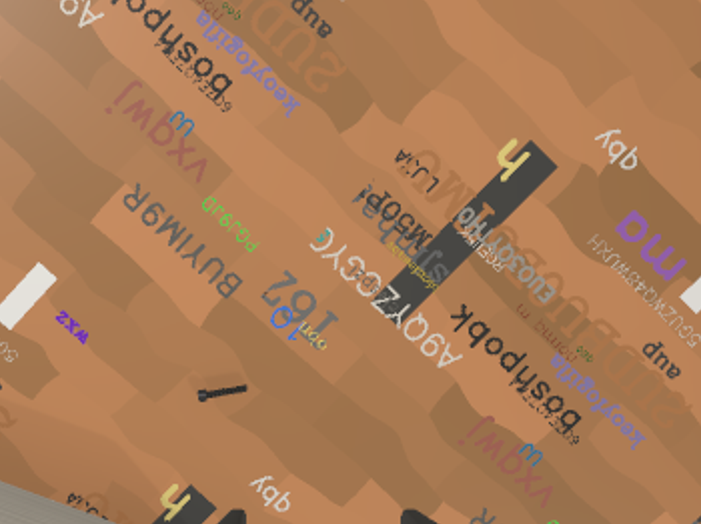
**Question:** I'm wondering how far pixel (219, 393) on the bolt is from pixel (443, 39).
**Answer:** Approximately 0.154m.

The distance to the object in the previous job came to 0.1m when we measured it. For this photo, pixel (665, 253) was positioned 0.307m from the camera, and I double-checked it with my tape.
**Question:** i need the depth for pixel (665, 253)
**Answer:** No need to estimate: it's 0.307m.

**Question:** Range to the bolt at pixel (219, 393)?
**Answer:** That's 0.29m.

